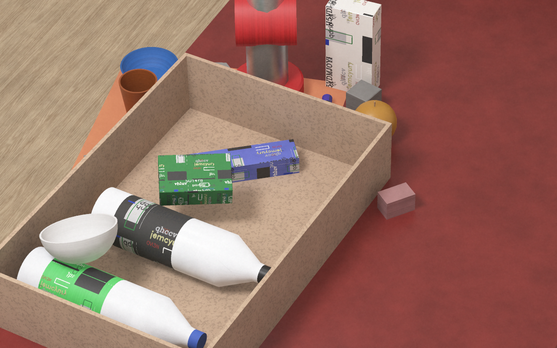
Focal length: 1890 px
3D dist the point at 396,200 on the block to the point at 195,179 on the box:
1.1 feet
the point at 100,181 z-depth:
10.2 feet
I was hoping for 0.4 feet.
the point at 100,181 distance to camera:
10.2 feet
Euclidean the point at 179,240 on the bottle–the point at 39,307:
0.8 feet
